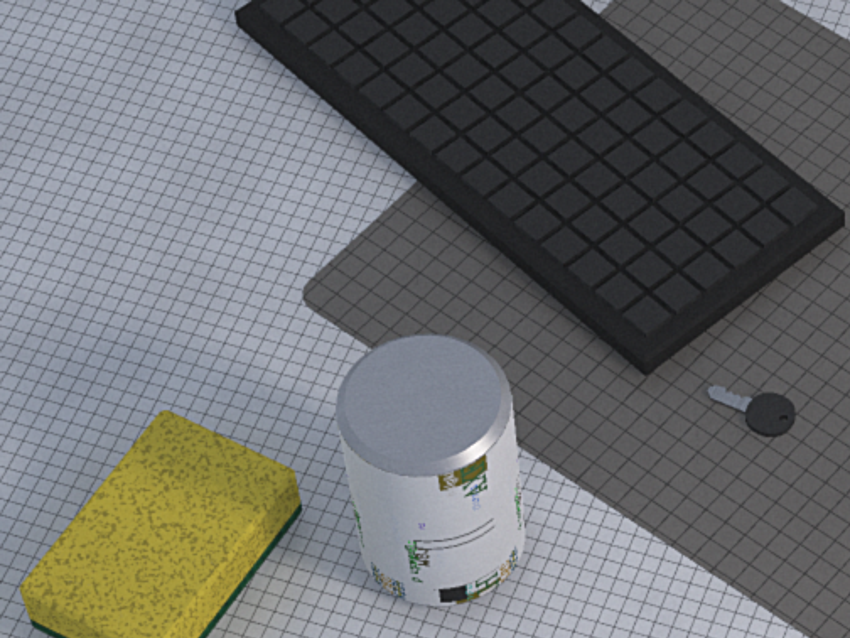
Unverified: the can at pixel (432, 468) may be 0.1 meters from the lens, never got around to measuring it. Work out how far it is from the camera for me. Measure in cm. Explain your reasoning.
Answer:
Physical size ≈ 7.1 cm
Endpoints: (350, 485), (516, 455)
Size in the image = √((516 − 350)² + (485 − 455)²) = 169 px
Focal length ≈ 3270 px
Distance = focal length × physical size ÷ size in the image = 3270 × 7.1 ÷ 169 = 137.4 cm
